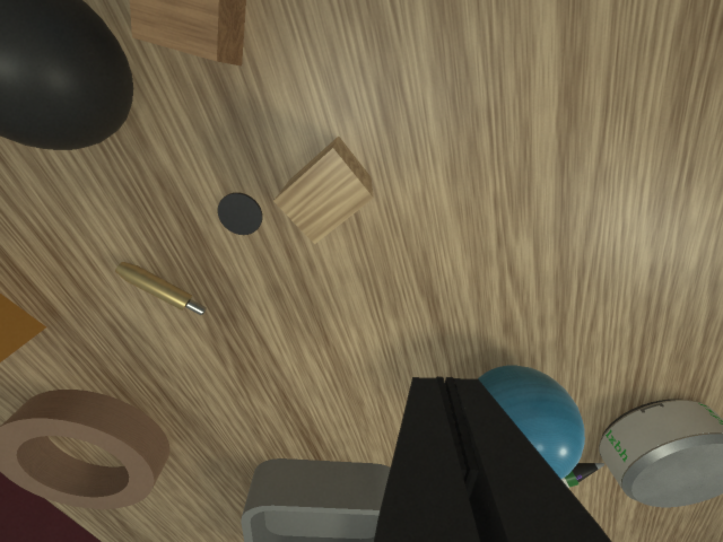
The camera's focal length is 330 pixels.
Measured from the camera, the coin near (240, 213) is 17.3 centimeters away.
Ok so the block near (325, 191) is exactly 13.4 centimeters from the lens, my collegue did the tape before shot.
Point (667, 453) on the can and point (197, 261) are 32.6 centimeters apart.
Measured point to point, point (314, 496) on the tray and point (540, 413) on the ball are 18.2 centimeters apart.
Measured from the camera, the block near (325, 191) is 13.4 centimeters away.
